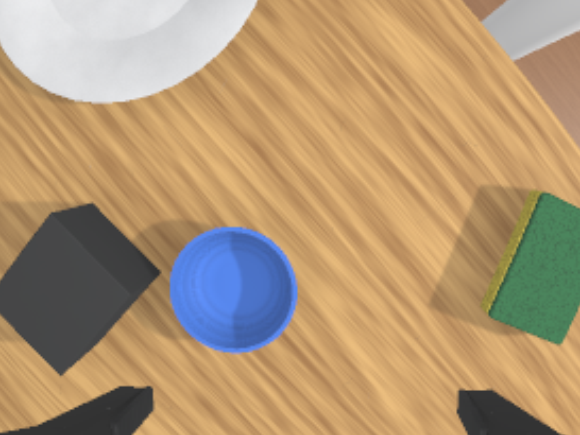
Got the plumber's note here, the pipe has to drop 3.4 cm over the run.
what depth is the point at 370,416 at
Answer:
38.8 cm or so.
